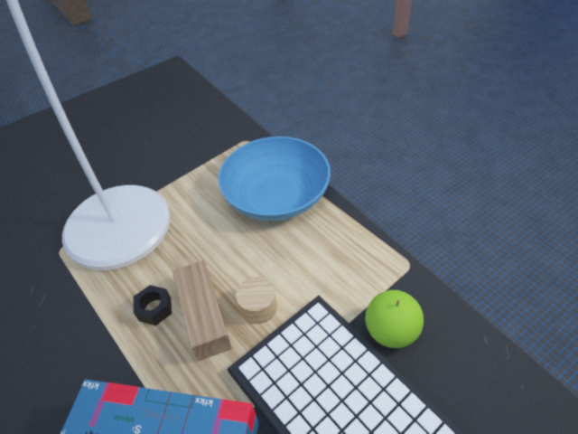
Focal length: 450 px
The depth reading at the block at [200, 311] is 0.482 m.
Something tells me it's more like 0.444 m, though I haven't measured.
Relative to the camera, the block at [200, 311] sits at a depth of 0.482 m.
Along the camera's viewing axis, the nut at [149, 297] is 0.529 m out.
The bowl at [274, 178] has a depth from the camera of 0.653 m.
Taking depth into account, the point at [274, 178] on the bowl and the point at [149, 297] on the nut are 0.243 m apart.
